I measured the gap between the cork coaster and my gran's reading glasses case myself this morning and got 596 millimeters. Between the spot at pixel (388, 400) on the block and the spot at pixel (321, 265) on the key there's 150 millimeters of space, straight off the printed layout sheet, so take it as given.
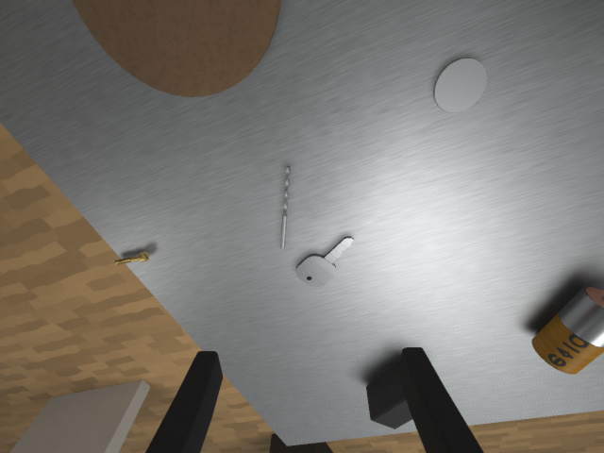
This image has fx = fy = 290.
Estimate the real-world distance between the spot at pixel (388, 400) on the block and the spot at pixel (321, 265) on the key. I get 150 millimeters.
